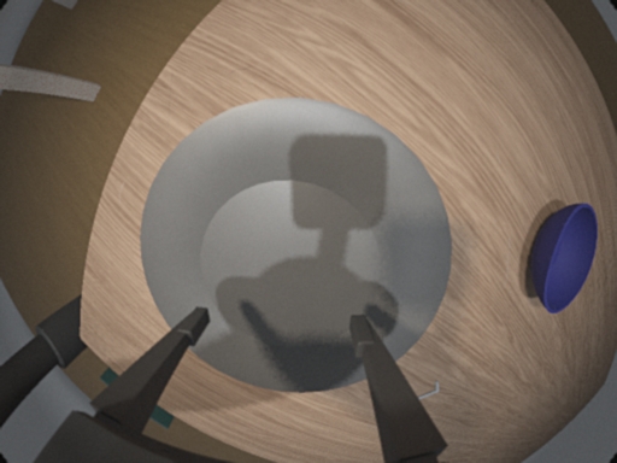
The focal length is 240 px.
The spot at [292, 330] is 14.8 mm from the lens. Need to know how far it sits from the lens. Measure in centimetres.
That 14.8 mm doesn't fit this picture. I'd estimate 14.8 centimetres.

